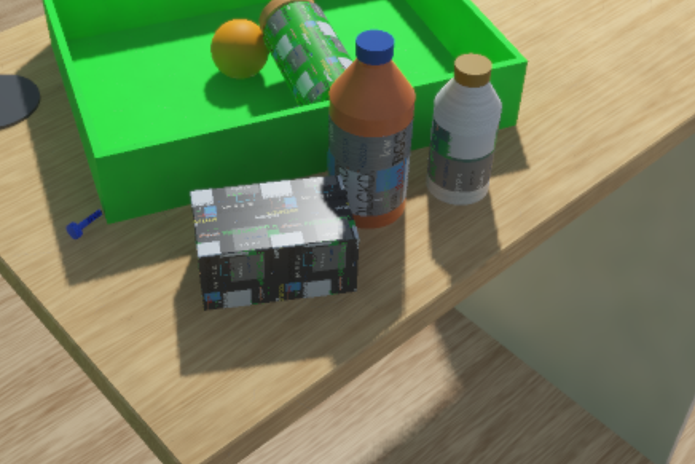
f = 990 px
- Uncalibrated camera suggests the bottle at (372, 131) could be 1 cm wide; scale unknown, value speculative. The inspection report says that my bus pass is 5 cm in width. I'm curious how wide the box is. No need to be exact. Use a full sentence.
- The physical width of the box comes out to 12 cm.
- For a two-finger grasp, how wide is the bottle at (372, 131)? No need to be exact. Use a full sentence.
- The width across the bottle at (372, 131) works out to 7 cm.
